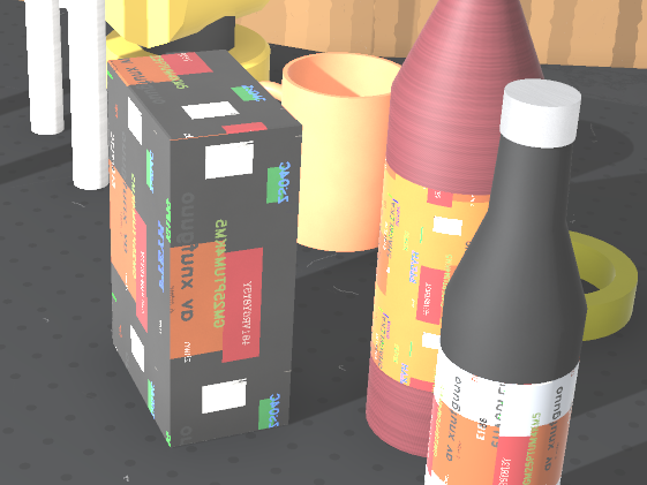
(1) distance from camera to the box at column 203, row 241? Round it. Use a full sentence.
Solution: The camera sees the box at column 203, row 241 at a depth of 27 inches.
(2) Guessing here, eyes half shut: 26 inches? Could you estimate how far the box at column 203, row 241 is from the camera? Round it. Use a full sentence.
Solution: The camera depth at the box at column 203, row 241 is 27 inches.
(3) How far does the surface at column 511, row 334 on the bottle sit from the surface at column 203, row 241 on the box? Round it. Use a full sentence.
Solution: As the crow flies, the surface at column 203, row 241 on the box to the surface at column 511, row 334 on the bottle is 7 inches.
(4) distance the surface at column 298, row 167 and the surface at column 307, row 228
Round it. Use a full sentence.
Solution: The direct distance between the surface at column 298, row 167 and the surface at column 307, row 228 works out to 10 inches.
